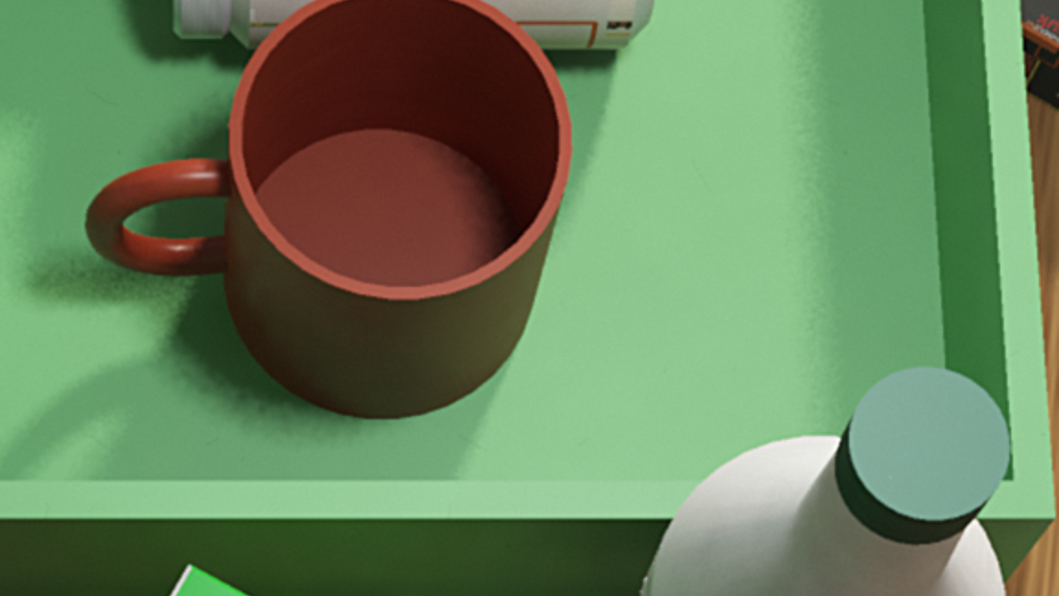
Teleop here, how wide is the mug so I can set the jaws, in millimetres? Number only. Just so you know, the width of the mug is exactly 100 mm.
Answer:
100
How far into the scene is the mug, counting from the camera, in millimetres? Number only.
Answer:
1102
